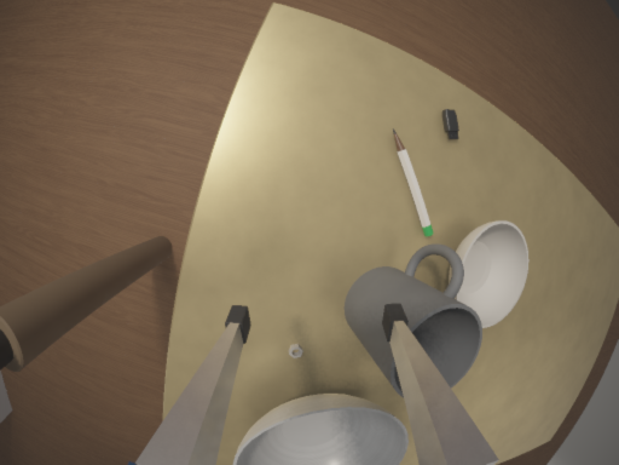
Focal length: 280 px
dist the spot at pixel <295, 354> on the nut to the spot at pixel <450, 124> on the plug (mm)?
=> 296
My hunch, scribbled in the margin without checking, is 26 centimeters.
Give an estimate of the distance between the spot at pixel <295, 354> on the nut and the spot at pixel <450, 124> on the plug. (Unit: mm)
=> 296
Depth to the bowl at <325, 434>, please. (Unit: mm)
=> 295
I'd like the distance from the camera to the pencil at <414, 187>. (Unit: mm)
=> 267
